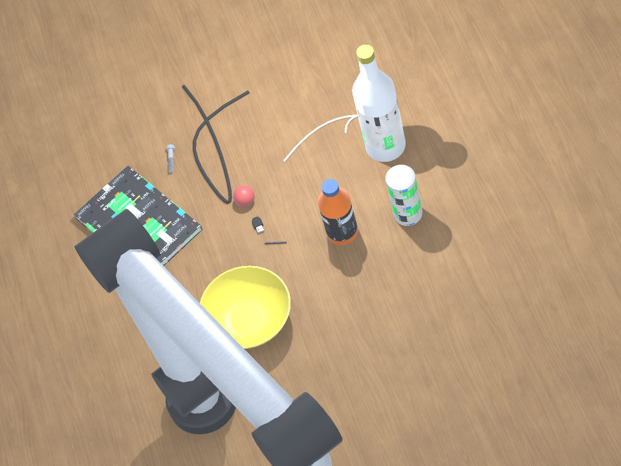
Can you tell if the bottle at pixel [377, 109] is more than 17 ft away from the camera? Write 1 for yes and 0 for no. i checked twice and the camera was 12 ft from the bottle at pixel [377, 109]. 0
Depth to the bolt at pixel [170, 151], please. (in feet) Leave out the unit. 13
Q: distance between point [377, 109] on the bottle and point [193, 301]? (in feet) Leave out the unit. 2
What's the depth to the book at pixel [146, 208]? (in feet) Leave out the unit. 13
